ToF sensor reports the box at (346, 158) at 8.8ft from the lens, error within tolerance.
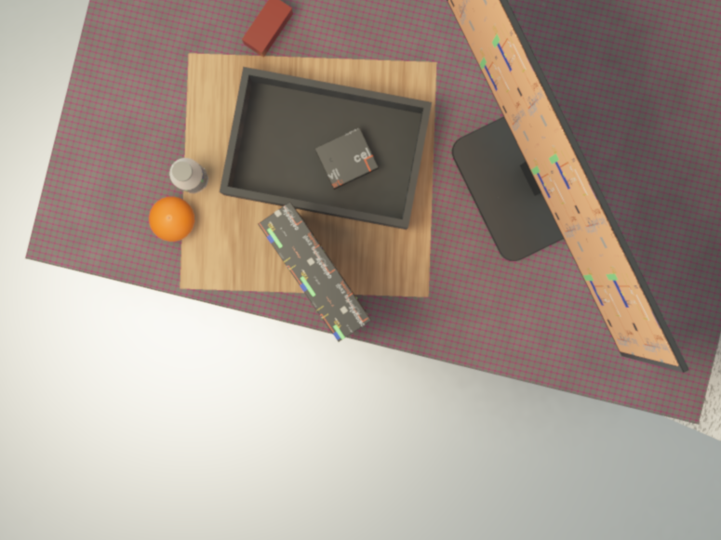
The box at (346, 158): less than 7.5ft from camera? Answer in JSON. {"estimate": false}
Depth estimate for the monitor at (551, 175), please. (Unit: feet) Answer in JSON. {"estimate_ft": 7.7}
